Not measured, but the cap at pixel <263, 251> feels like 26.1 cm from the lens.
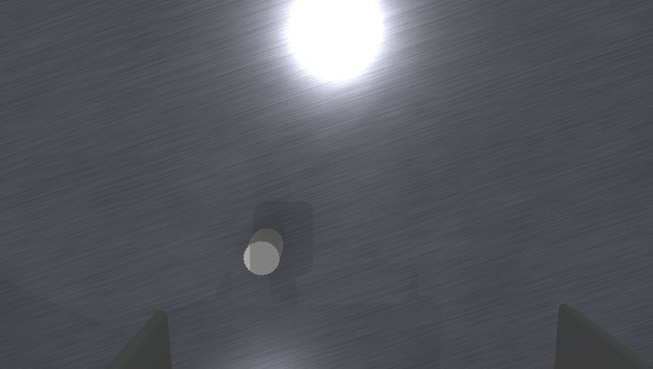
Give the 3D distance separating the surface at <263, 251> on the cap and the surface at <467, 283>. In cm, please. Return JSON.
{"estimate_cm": 13.9}
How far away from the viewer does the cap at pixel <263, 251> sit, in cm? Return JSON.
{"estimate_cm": 22.5}
